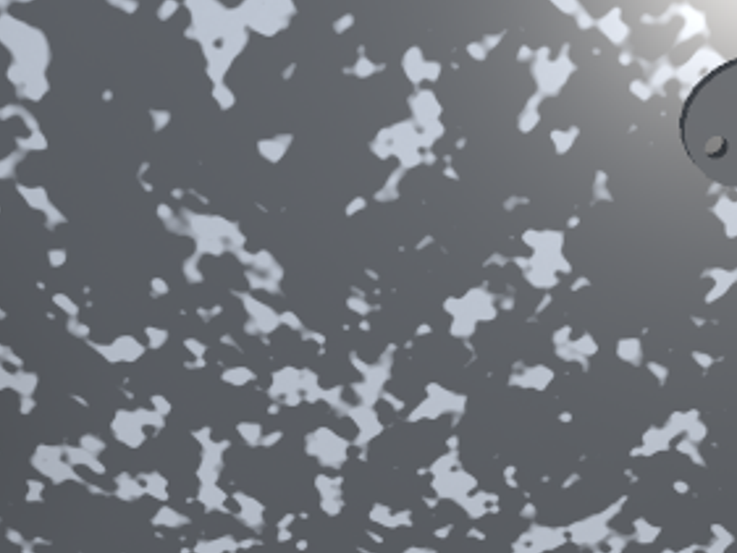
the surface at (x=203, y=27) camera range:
14.2 cm
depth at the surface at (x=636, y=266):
15.5 cm
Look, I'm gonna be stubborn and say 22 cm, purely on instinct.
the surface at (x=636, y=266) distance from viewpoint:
15.5 cm
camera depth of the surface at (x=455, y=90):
14.3 cm
